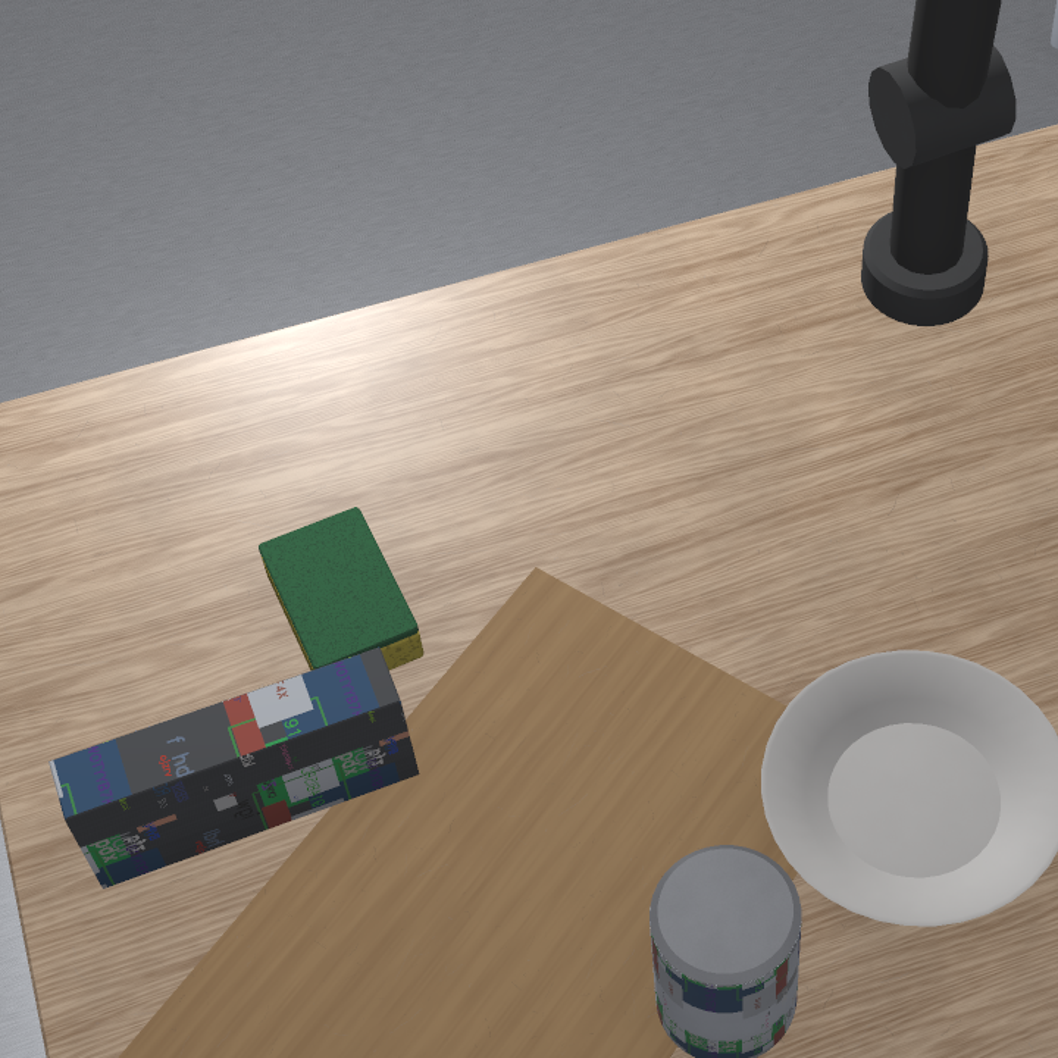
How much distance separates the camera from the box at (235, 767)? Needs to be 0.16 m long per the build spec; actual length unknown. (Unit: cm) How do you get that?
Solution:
Real size ≈ 17.7 cm
Endpoints: (69, 827), (401, 709)
Size in pixels = √((401 - 69)² + (827 - 709)²) = 352 px
Focal length ≈ 2140 px
Depth = focal length · real size / size in pixels = 2140 · 17.7 / 352 = 107.6 cm
